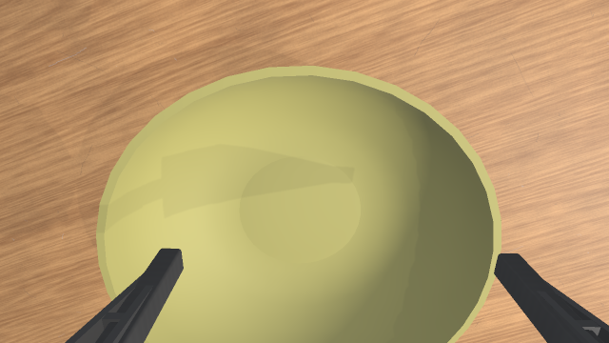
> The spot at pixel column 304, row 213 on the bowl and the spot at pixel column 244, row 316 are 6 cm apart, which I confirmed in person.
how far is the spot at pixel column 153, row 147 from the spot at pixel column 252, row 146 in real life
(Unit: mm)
45 millimeters
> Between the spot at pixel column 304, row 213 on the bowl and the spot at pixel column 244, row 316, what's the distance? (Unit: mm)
60 millimeters
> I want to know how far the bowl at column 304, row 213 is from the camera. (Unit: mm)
175 millimeters
